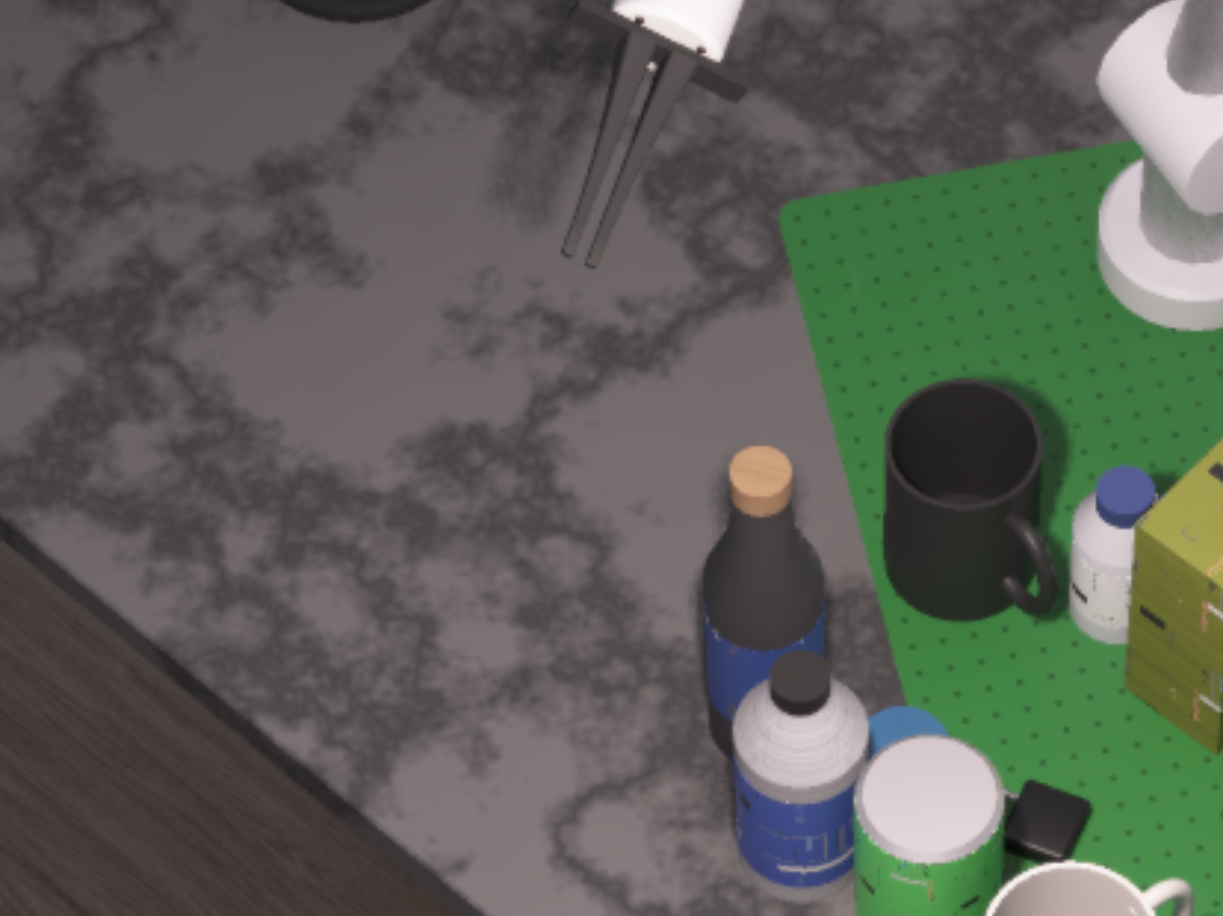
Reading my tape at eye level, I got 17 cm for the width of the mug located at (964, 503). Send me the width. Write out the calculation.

True span ~ 17.0 cm (your figure)
So the width is 17.0 cm.
